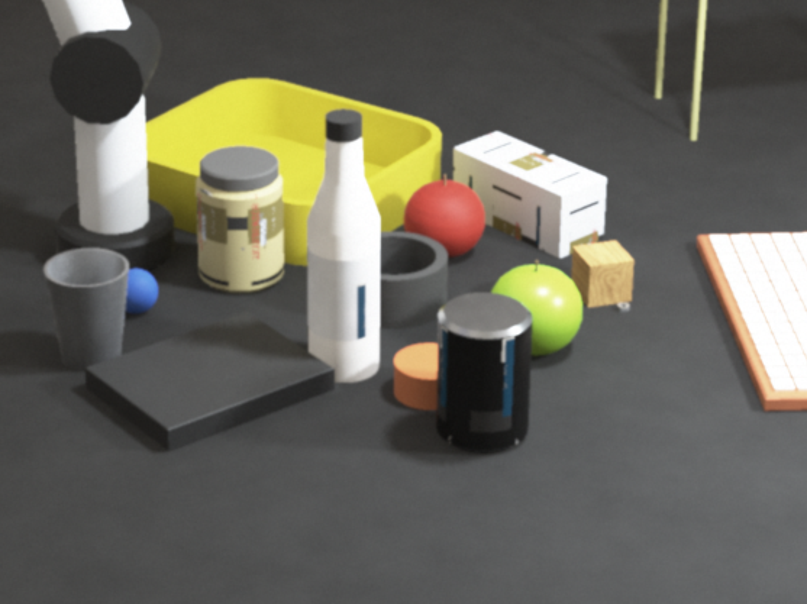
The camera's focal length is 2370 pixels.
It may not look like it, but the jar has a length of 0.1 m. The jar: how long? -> 0.1 m
